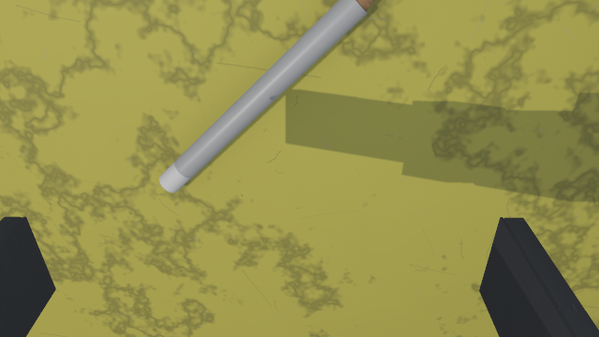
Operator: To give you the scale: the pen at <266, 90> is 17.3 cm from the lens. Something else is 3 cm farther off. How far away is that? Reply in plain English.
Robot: It works out to 20.3 cm.
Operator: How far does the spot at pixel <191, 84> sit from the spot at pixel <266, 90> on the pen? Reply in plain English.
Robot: Straight line: 3.4 cm.
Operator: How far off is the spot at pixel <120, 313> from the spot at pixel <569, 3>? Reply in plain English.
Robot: Straight line: 26.1 cm.
